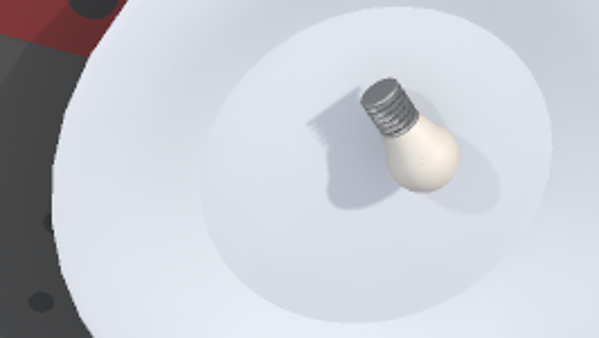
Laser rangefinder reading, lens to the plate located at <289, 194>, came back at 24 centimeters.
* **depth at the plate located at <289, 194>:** 24 centimeters
